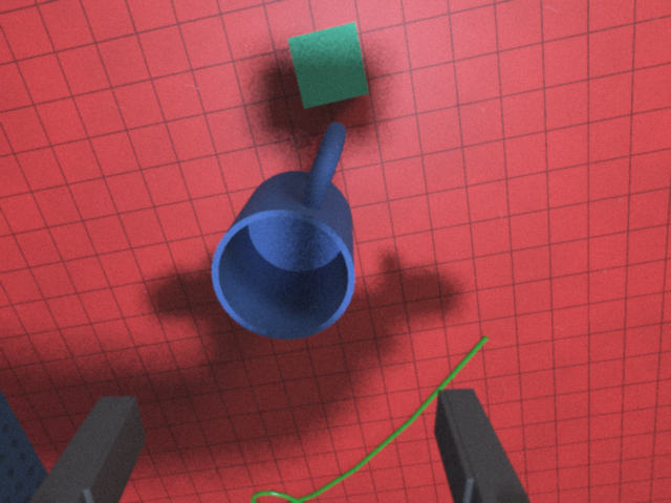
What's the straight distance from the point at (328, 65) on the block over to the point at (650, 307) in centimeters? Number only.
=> 25.1
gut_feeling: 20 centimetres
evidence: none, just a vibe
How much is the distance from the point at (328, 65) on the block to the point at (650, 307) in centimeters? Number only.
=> 25.1
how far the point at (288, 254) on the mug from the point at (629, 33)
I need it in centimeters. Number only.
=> 21.7
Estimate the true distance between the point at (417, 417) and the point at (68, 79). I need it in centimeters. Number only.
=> 30.5
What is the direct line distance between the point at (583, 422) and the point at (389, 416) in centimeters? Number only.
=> 13.8
